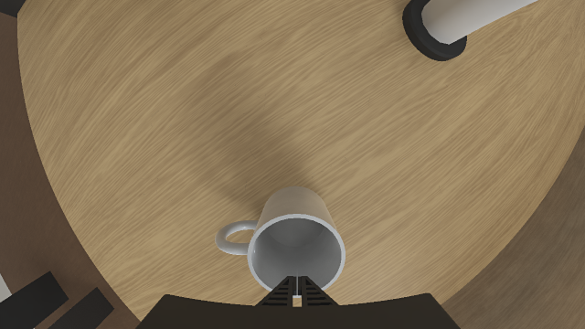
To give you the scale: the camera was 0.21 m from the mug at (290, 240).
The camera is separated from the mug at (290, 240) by 0.21 m.
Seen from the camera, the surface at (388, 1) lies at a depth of 0.187 m.
